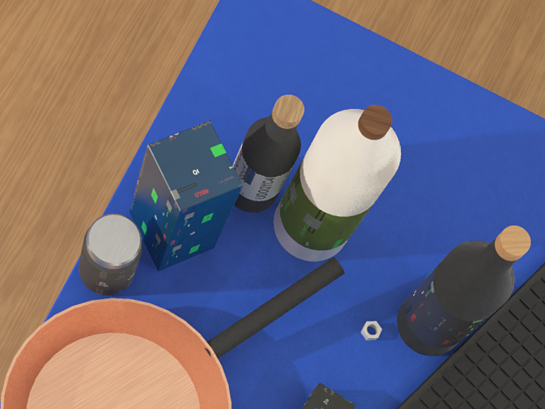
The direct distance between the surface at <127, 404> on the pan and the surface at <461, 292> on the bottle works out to 0.38 metres.
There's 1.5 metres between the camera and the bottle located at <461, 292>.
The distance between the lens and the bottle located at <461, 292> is 1.5 metres.
